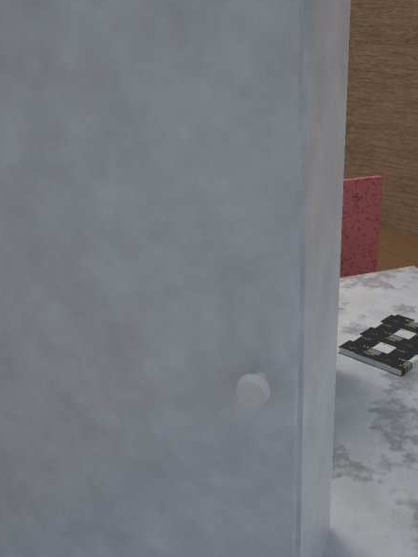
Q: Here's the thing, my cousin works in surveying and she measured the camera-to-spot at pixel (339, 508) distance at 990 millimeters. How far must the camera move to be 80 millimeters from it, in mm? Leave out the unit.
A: 910
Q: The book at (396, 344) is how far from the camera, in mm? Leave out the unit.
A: 1451
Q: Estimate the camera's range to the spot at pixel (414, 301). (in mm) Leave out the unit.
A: 1714
